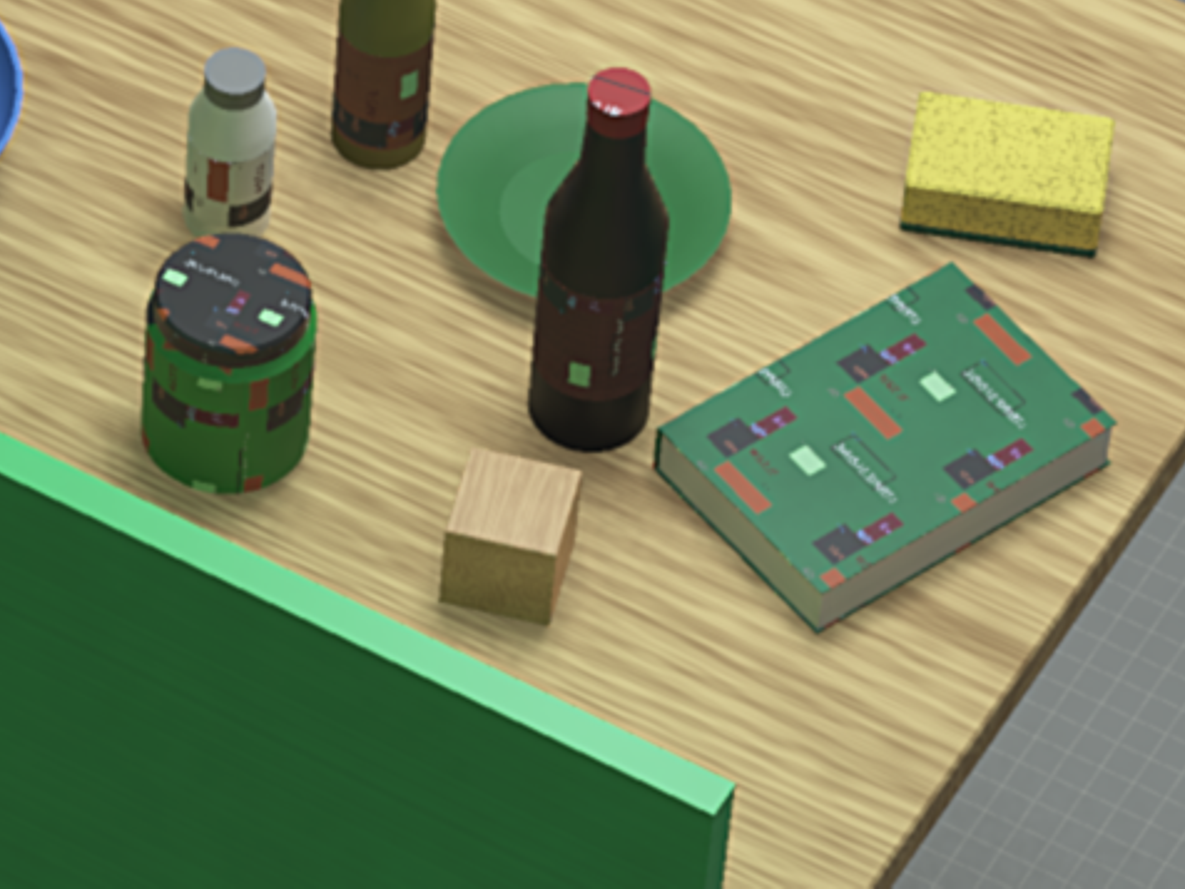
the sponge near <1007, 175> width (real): 0.1 metres
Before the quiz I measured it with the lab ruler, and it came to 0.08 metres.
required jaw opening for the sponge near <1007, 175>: 0.08 metres
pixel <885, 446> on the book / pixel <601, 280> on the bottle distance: 0.15 metres
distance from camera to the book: 4.17 metres
